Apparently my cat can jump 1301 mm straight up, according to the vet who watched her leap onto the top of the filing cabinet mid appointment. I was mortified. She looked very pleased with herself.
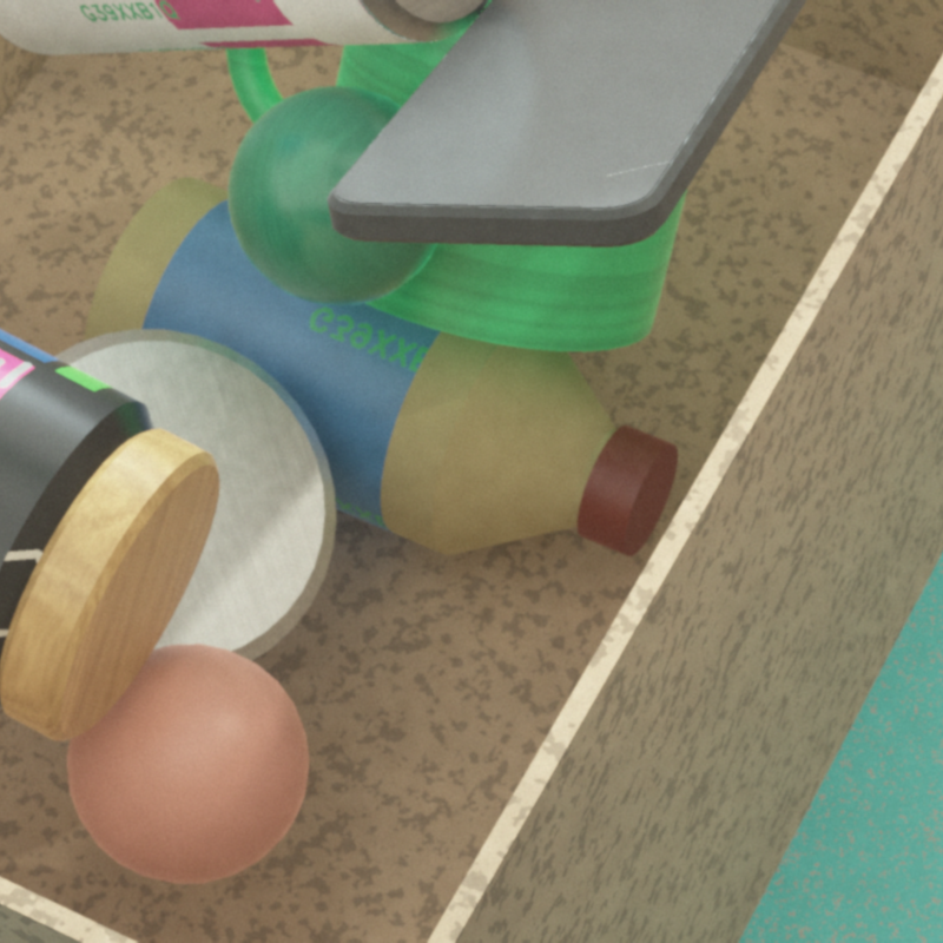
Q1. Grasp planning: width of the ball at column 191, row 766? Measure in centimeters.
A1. 5.2 centimeters

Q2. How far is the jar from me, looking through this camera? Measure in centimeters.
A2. 63.7 centimeters

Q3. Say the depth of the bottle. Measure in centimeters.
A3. 76.9 centimeters

